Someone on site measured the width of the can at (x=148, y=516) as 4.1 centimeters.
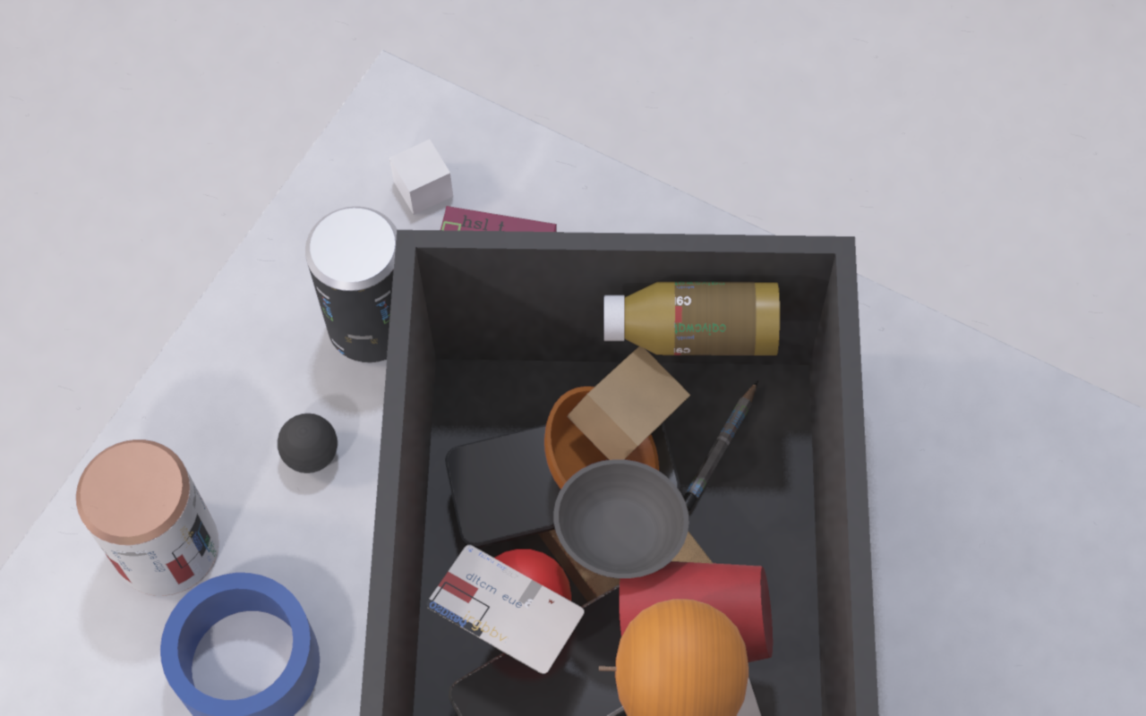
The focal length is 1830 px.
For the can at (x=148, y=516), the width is 4.1 centimeters.
